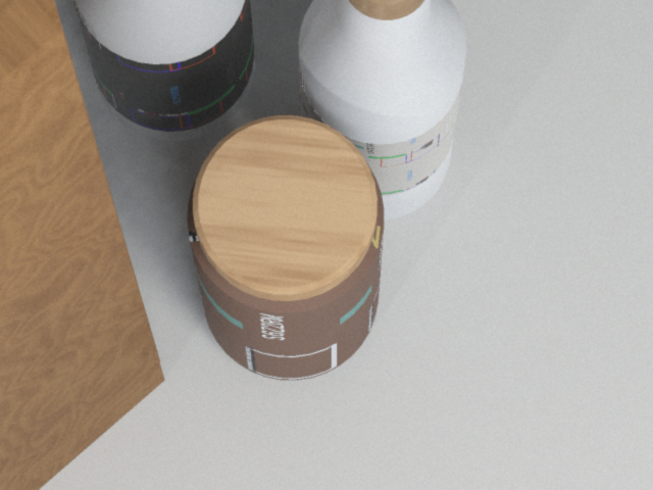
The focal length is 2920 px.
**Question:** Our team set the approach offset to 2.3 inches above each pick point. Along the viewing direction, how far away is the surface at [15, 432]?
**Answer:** 40.6 inches

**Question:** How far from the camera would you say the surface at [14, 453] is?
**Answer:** 41.6 inches

